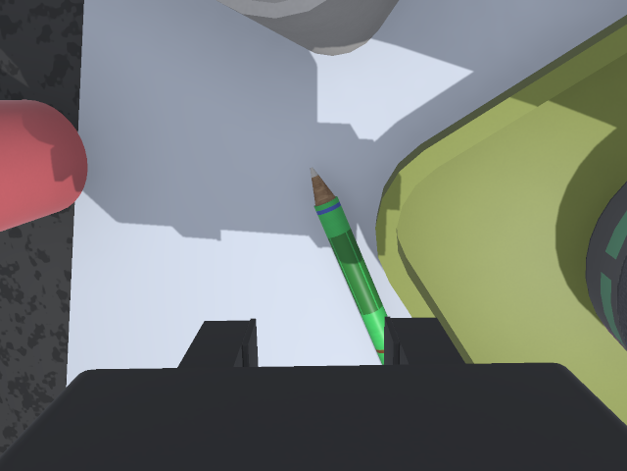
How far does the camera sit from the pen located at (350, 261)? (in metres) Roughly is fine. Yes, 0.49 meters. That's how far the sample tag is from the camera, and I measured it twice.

0.18 meters.

